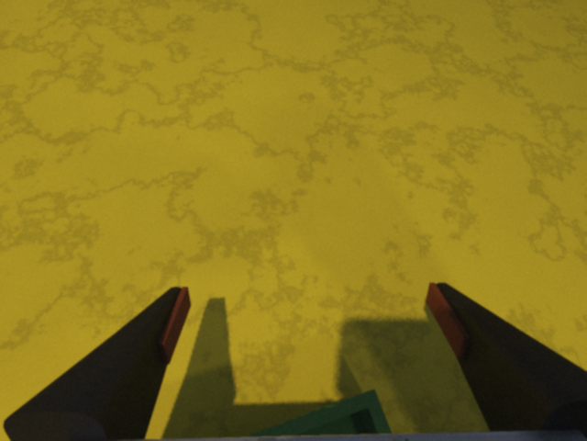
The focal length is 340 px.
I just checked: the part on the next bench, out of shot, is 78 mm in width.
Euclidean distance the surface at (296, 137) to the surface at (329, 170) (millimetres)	37
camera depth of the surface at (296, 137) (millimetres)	252
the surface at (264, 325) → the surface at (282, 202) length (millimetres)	79
